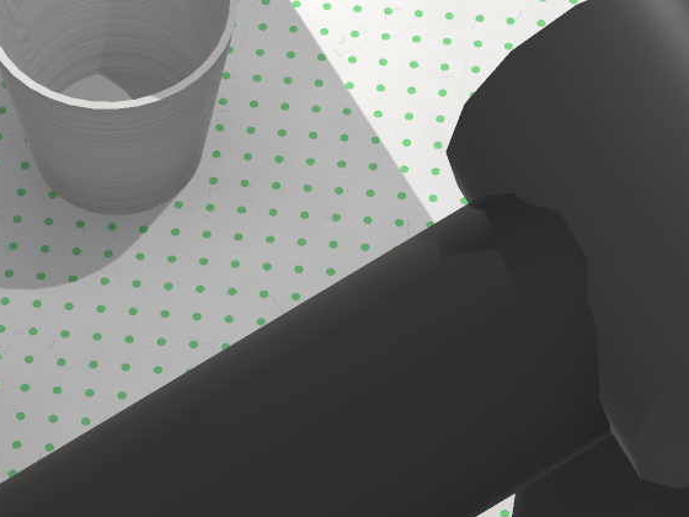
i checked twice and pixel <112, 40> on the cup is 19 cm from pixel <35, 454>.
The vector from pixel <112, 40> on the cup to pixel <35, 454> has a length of 19 cm.
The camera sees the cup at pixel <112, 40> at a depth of 181 cm.
